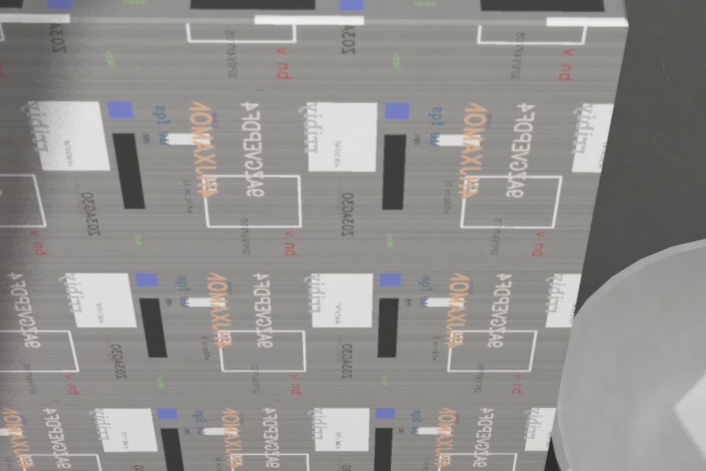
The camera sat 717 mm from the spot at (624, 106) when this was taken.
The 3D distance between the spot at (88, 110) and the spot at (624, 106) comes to 377 mm.
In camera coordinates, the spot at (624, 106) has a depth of 717 mm.
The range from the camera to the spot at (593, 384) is 596 mm.
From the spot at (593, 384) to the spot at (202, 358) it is 184 mm.
